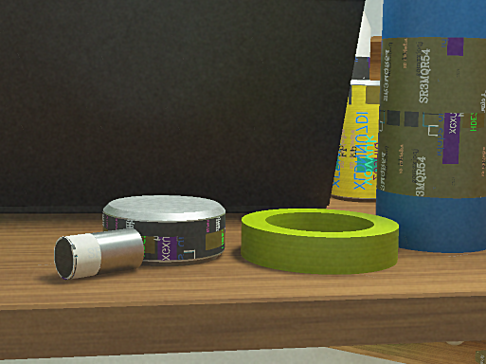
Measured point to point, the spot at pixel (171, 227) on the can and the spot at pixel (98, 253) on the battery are 5.5 centimetres apart.
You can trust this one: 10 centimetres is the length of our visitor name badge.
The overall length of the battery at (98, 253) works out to 5.5 centimetres.
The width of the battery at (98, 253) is 2.5 centimetres.
